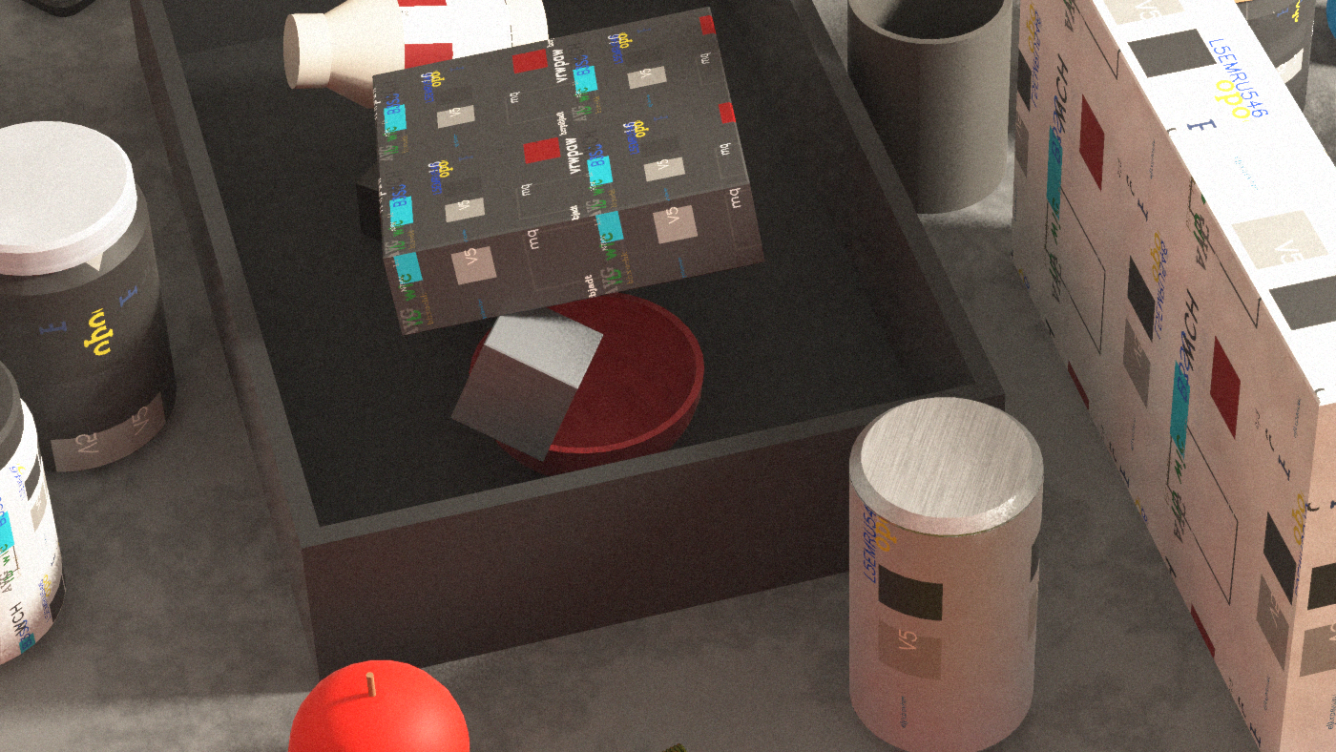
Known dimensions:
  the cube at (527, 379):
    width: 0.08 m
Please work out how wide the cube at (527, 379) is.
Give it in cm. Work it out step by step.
Physical size = 8.0 cm (from the question)
There's nothing to calculate: the width is 8.0 cm.
